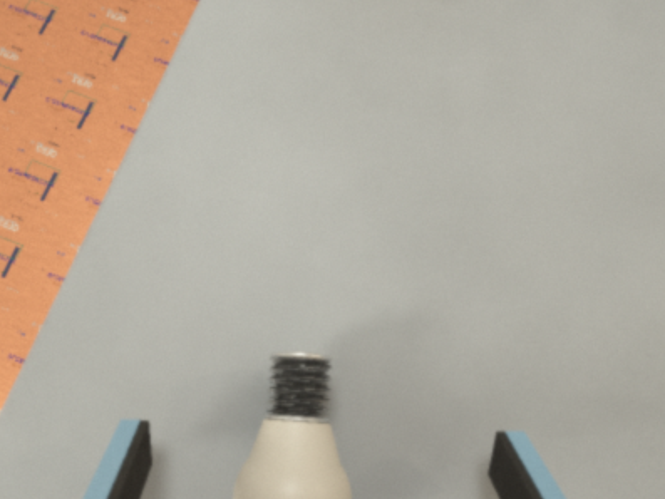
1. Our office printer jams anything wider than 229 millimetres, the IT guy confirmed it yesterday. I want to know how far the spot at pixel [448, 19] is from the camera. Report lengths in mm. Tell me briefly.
I'd estimate 200 millimetres.
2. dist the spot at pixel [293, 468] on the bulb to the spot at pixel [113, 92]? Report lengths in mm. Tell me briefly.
They're about 1165 millimetres apart.
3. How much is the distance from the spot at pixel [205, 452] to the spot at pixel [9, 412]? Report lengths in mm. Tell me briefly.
Close to 56 millimetres.
